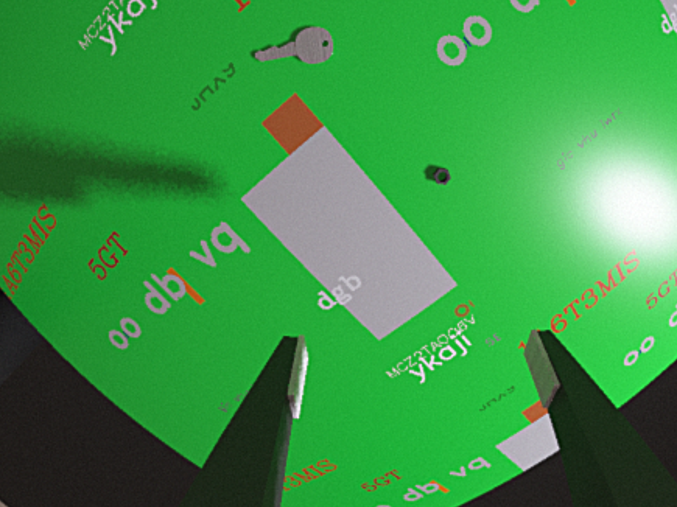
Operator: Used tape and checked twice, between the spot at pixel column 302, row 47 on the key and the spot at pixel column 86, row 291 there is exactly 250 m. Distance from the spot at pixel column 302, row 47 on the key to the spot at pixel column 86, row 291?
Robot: 250 m can't be right. It looks like about 252mm.
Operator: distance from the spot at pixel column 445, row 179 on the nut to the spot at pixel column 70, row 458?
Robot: Roughly 2577mm
